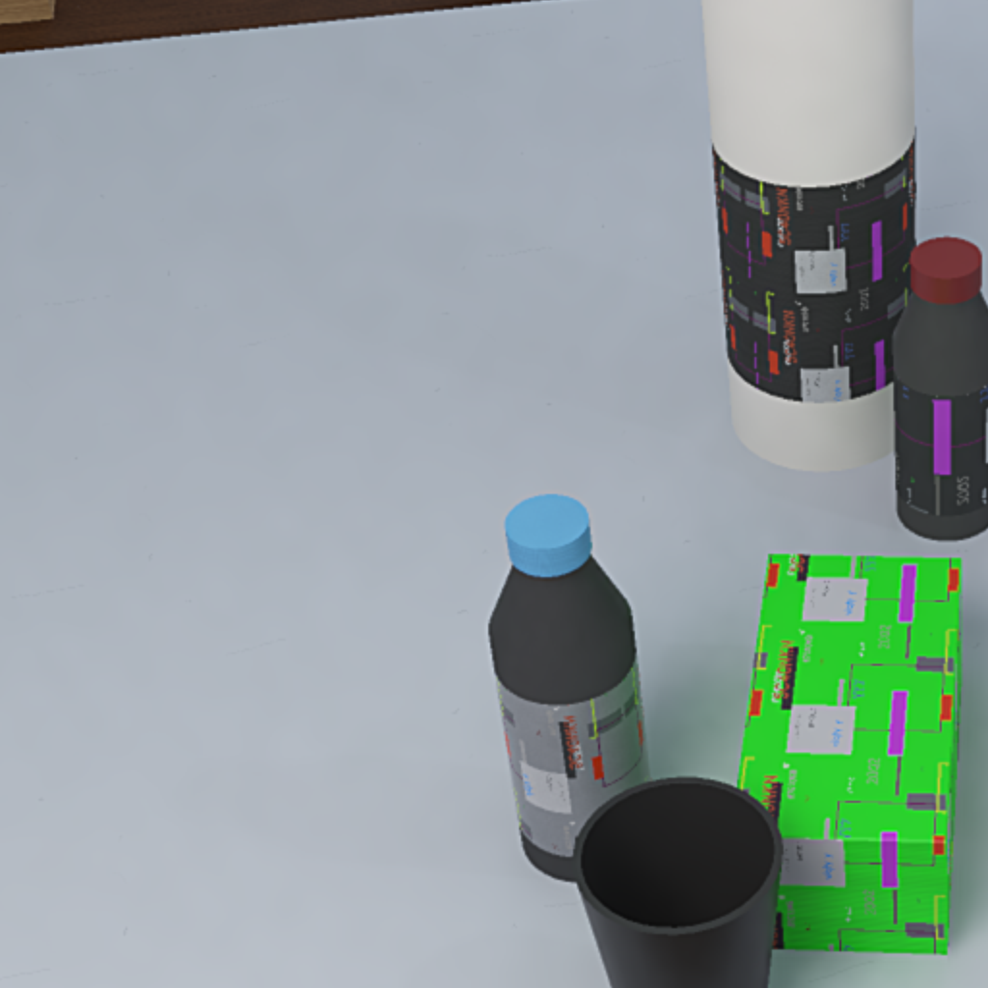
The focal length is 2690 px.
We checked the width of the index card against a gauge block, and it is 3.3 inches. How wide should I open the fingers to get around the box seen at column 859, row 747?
3.2 inches
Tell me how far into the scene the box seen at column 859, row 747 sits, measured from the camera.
39.6 inches
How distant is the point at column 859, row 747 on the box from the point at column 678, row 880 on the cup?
3.3 inches
